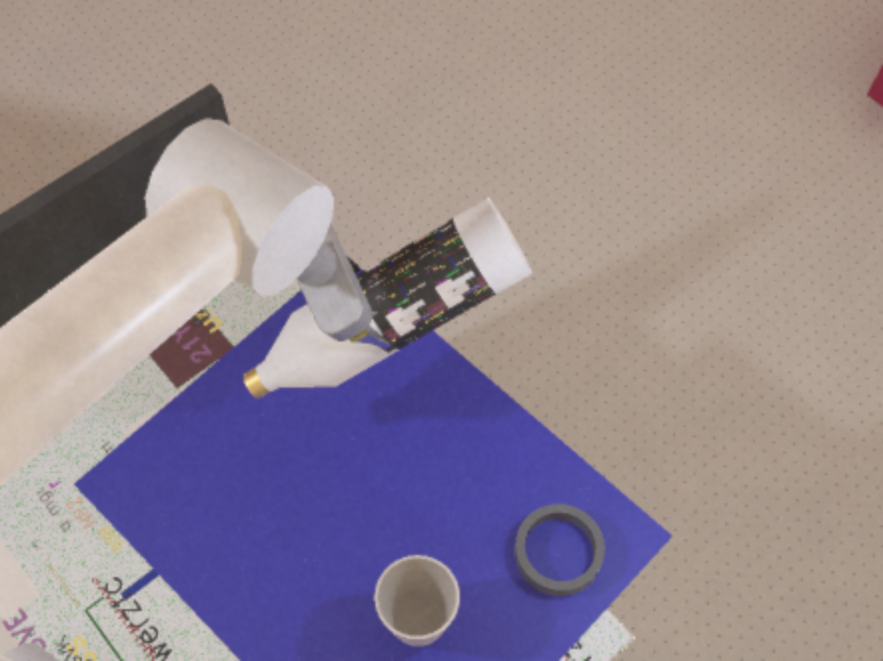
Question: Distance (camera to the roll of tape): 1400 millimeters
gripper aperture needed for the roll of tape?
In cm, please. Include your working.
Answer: Distance ~ 140.0 cm (as stated)
Endpoints: (516, 549), (604, 549)
Size in pixels = 604 - 516 = 88 px
Focal length ~ 1150 px
True size = distance * size in pixels / focal length = 140.0 * 88 / 1150 = 10.7 cm
